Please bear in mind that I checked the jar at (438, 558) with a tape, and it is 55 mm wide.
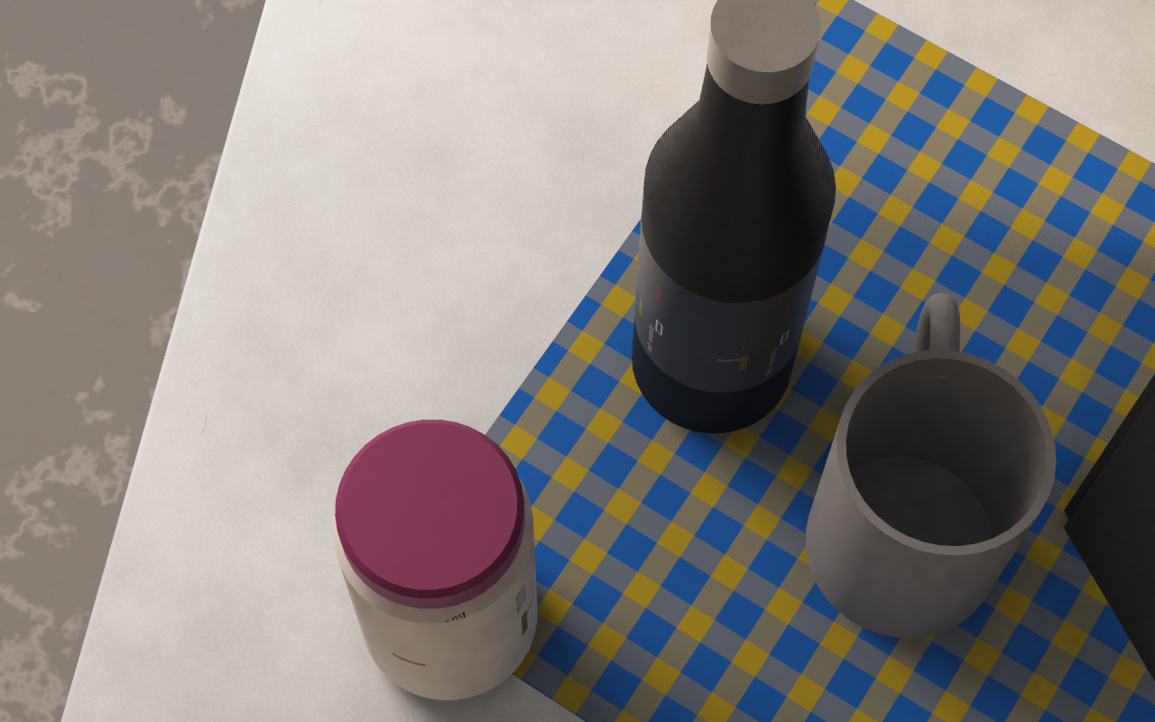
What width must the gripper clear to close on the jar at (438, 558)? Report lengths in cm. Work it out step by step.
True size ≈ 5.5 cm (your figure)
Answer: 5.5 cm
